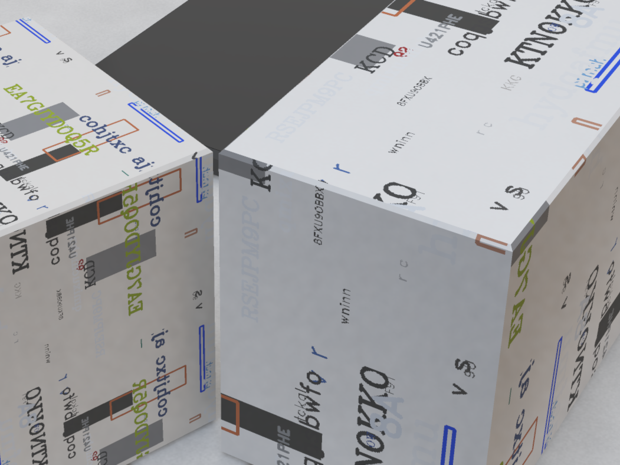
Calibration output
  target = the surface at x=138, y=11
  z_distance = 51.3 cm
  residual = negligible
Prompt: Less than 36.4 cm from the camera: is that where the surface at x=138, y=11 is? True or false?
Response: false

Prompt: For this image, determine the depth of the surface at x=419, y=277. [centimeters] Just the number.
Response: 29.2

